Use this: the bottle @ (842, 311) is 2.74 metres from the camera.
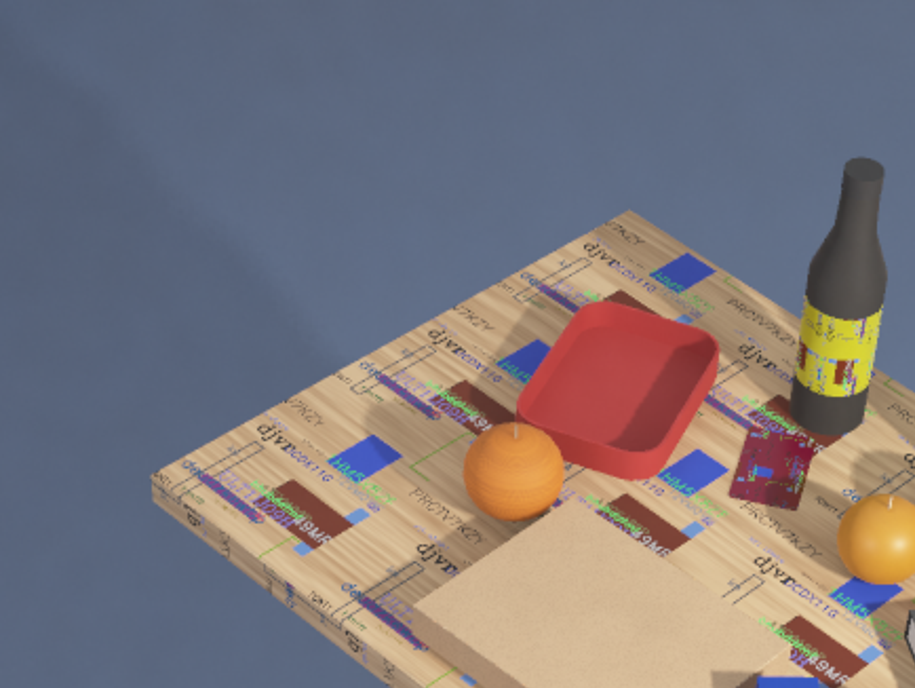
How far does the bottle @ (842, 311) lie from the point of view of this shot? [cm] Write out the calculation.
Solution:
Distance from the camera = 274.0 cm (given)
So the depth is 274.0 cm.
